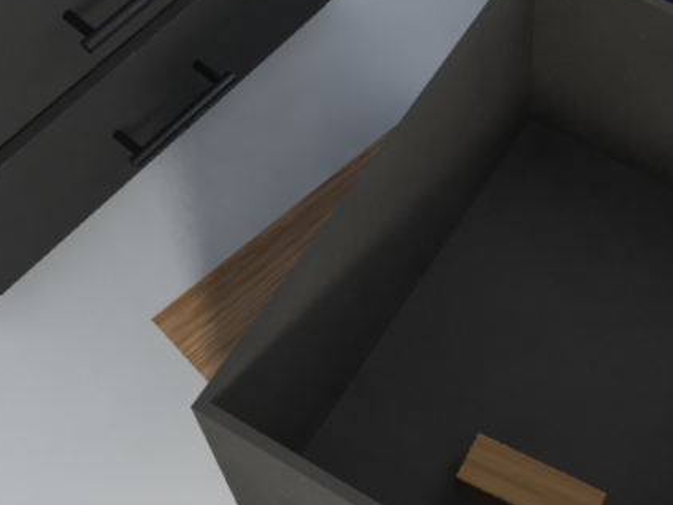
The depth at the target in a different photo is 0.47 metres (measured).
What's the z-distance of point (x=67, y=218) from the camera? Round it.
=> 1.15 metres
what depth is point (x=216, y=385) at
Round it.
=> 0.88 metres
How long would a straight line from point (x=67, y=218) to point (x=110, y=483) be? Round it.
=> 0.2 metres
